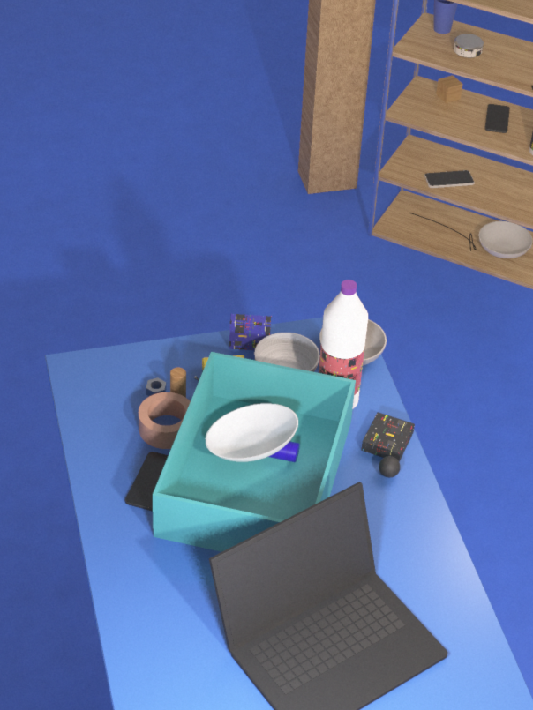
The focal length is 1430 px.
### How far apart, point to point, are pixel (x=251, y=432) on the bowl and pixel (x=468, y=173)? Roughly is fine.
About 1.9m apart.

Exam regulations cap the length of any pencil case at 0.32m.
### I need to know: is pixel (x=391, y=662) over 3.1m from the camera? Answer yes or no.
no

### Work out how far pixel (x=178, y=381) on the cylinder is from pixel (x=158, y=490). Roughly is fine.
0.4m or so.

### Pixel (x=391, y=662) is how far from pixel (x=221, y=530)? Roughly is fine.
roughly 0.4m

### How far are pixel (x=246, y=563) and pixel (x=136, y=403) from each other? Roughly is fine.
They're about 0.6m apart.

